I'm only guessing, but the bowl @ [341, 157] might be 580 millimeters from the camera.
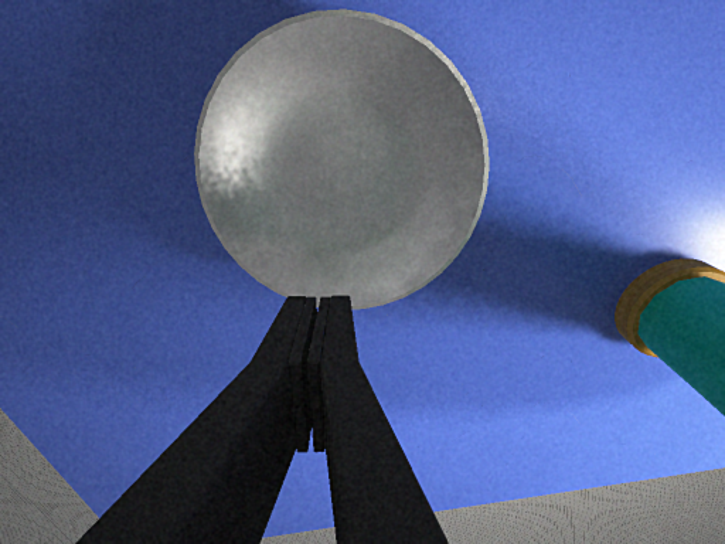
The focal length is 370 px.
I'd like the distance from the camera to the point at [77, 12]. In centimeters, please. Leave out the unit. 23.5
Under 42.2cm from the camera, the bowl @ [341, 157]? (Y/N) Y
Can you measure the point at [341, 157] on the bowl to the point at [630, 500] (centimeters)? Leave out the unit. 190
